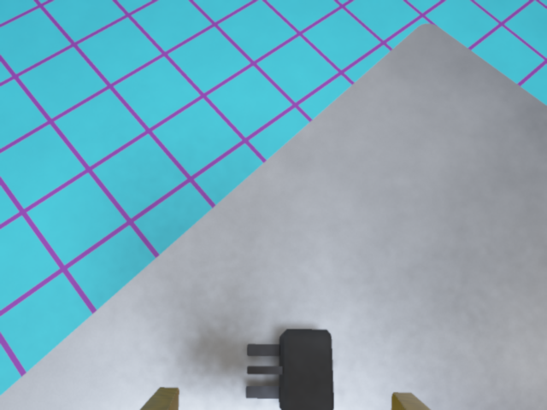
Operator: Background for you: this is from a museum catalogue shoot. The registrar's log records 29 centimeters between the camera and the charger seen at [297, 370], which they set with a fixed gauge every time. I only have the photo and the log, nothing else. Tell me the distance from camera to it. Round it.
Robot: 29 centimeters.
